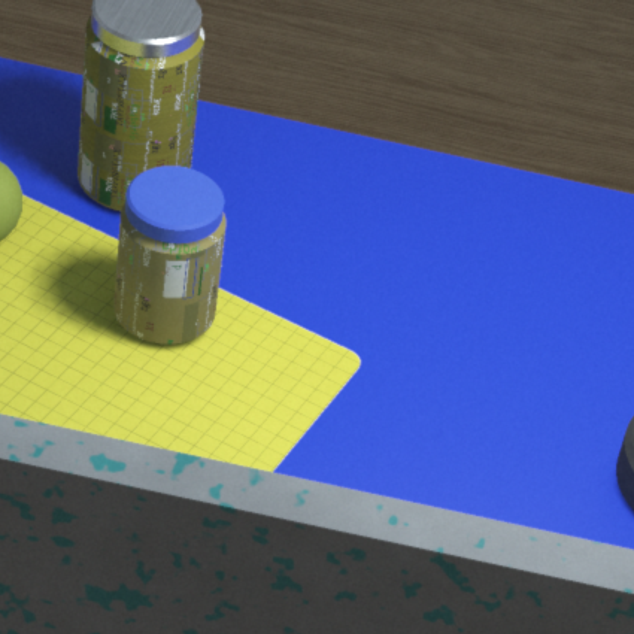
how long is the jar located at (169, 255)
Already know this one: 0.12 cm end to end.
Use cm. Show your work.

0.12 cm can't be right, so I'll go by the picture.
Distance from the camera: about 146.5 cm
Edges: (159, 342), (179, 167)
Apparent span = sqrt((179 - 159)^2 + (342 - 167)^2) = 176 px
Focal length: about 2260 px
Physical span = distance from the camera * apparent span / focal length = 146.5 * 176 / 2260 = 11.4 cm
